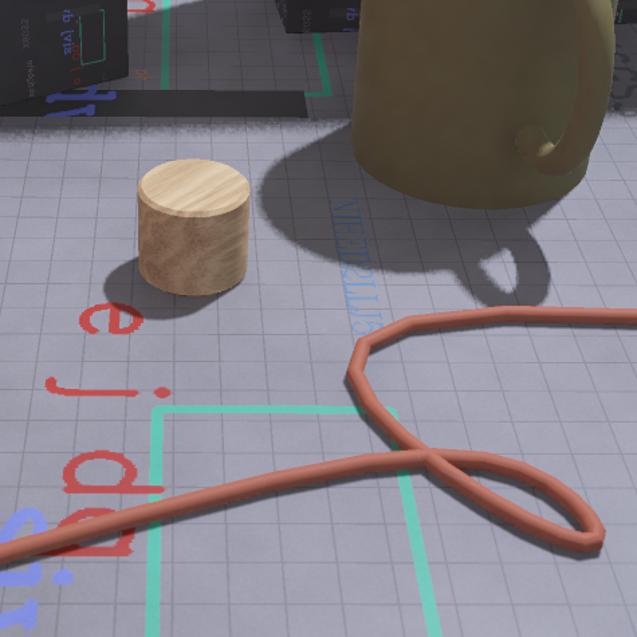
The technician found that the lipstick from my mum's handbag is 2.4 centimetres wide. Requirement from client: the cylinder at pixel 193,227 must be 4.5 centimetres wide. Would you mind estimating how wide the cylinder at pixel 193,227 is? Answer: 3.3 centimetres.
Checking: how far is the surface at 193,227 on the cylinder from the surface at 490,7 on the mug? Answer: 11.5 centimetres.
